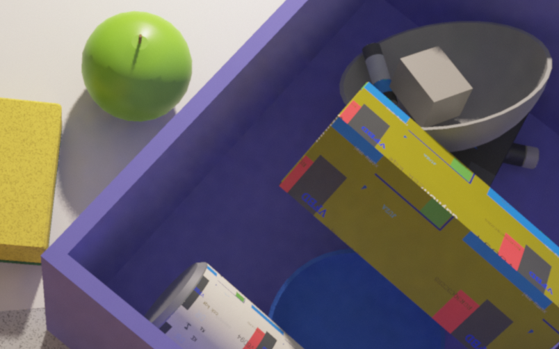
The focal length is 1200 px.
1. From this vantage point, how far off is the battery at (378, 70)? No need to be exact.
35 in
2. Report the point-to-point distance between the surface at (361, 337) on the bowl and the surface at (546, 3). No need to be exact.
11 in
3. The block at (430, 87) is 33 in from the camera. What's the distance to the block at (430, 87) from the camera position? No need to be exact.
33 in
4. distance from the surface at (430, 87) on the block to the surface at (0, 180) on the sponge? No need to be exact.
12 in
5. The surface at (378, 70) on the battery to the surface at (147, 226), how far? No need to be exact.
8 in
